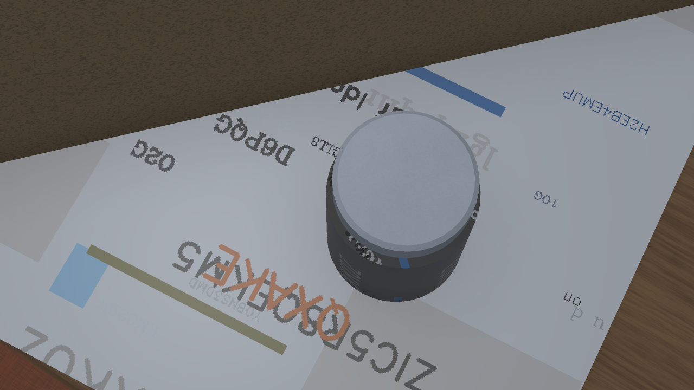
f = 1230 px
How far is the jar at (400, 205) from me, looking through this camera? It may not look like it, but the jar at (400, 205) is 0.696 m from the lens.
0.696 m
